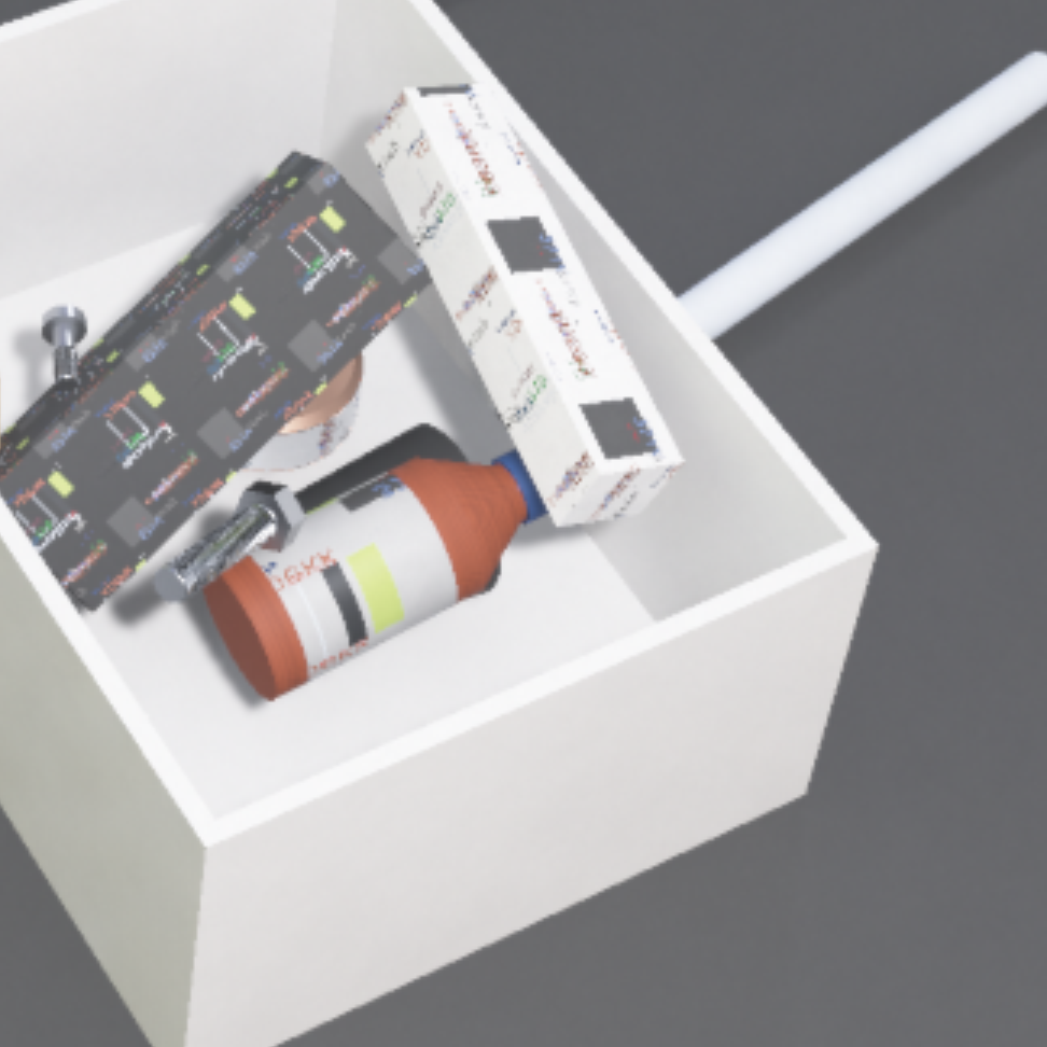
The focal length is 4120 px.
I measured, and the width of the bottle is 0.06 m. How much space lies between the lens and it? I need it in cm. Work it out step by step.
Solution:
Real size ~ 6.0 cm (your figure)
Edges: (345, 496), (413, 625)
Size in pixels = sqrt((413 - 345)**2 + (625 - 496)**2) = 146 px
Distance from the camera = focal length * real size / size in pixels = 4120 * 6.0 / 146 = 169.3 cm
